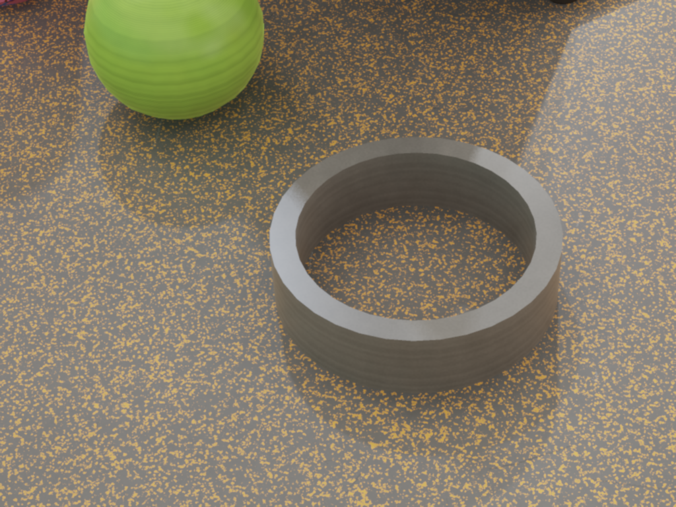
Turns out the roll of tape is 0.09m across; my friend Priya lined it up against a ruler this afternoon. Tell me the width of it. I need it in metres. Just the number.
0.09
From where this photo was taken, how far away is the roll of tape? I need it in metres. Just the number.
0.451
